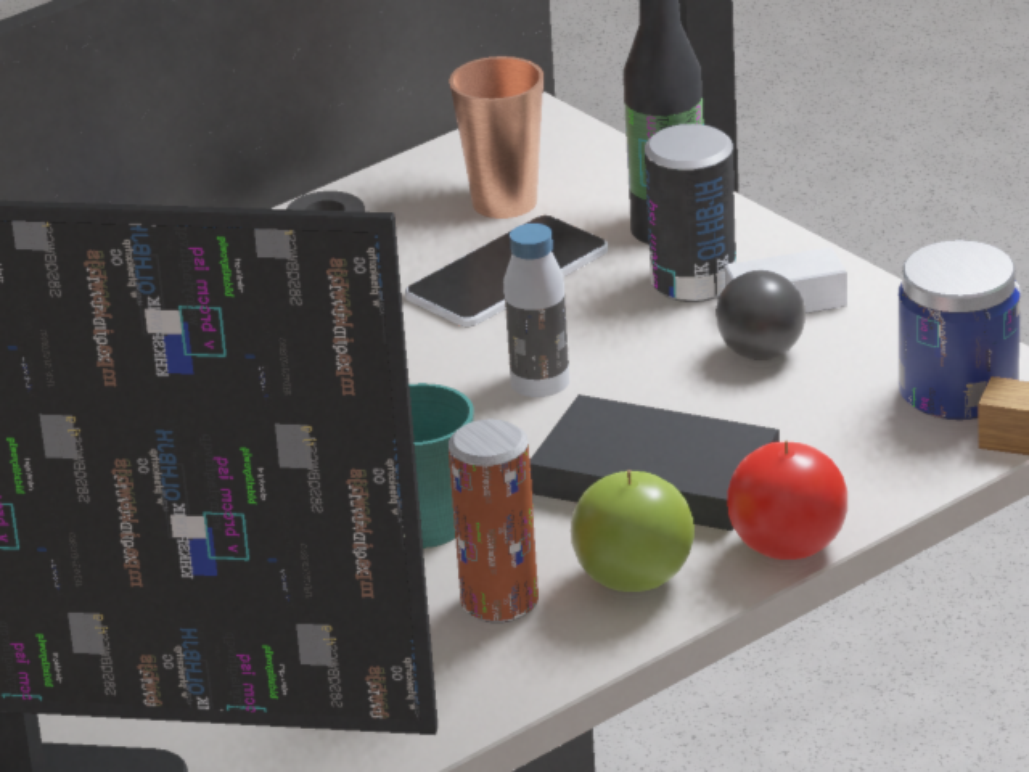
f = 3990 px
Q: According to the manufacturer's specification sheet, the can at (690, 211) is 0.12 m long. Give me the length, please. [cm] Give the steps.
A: Real size = 12.0 cm (as stated)
So the length is 12.0 cm.
